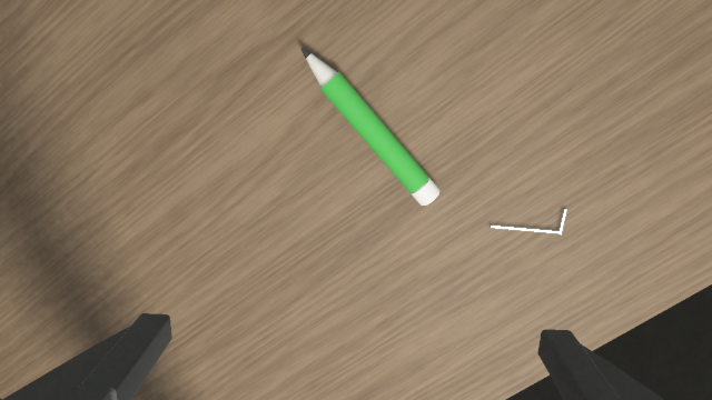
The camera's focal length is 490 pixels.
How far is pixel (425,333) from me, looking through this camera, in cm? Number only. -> 36.5
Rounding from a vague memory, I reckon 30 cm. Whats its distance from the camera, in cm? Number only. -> 36.5
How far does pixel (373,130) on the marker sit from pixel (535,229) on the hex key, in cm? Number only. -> 13.2
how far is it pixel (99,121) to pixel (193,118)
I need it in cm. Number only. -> 6.3
